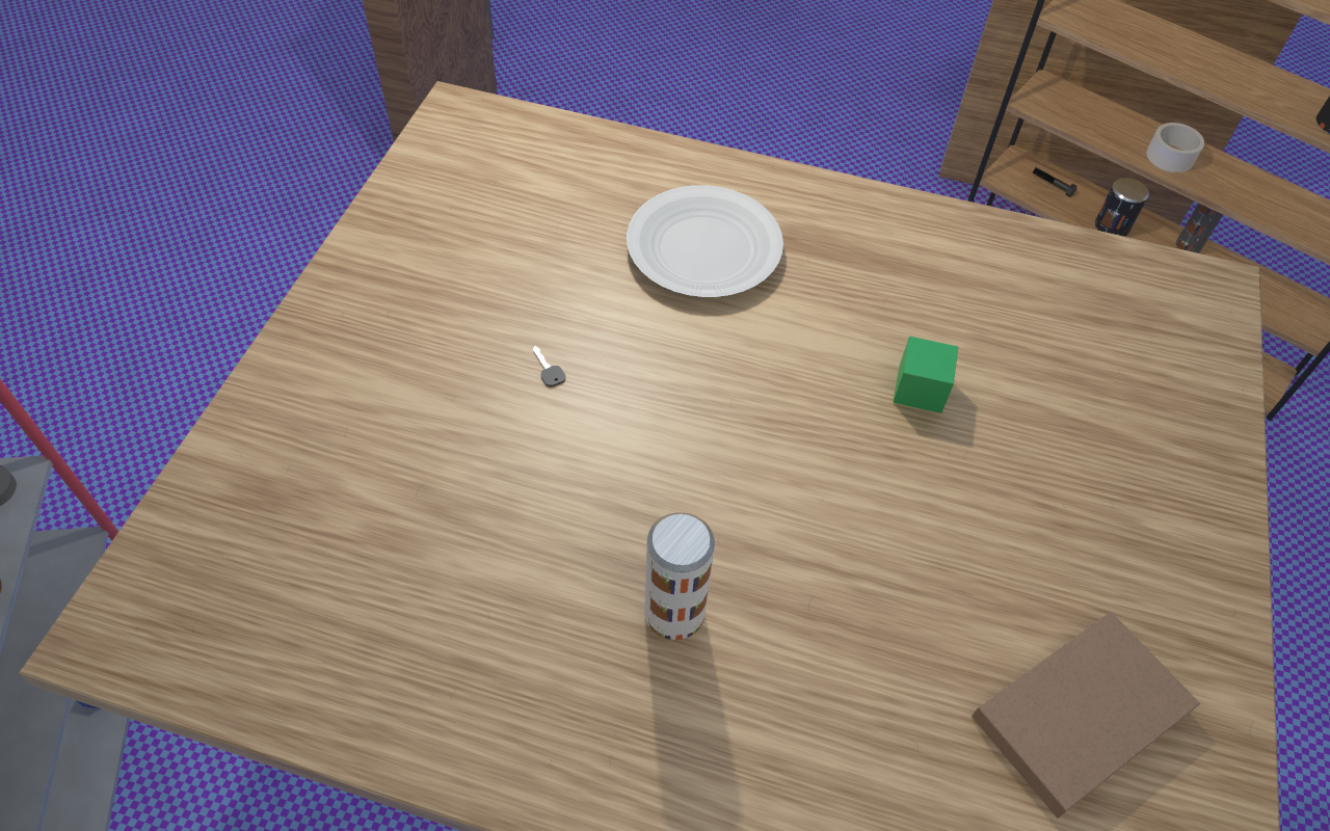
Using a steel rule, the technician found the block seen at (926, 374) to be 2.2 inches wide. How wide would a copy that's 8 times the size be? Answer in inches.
17.6
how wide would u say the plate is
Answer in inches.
7.2
